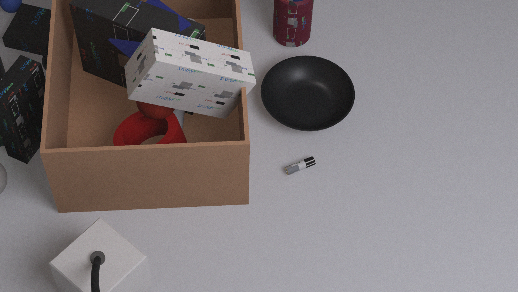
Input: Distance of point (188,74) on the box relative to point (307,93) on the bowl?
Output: Just about 32 centimetres.
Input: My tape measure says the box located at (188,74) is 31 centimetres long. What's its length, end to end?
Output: No need to estimate: it's 31 centimetres.
